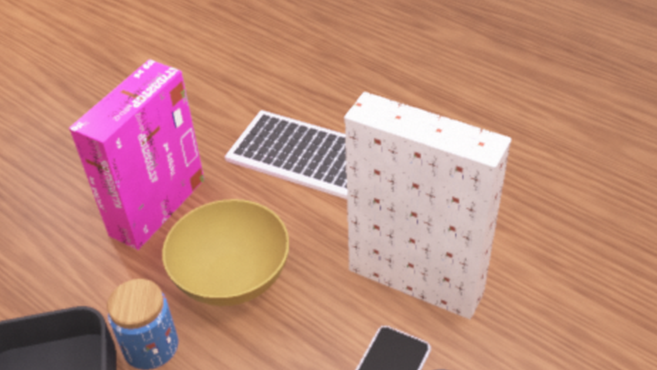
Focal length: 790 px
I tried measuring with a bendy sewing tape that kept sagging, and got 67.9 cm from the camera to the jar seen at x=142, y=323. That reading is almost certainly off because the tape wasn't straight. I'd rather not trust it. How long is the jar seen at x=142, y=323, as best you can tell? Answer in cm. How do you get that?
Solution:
Depth ≈ 105.2 cm
Edges: (128, 281), (156, 366)
Size in pixels = √((156 - 128)² + (366 - 281)²) = 89 px
True size = depth · size in pixels / focal length = 105.2 · 89 / 790 = 11.9 cm
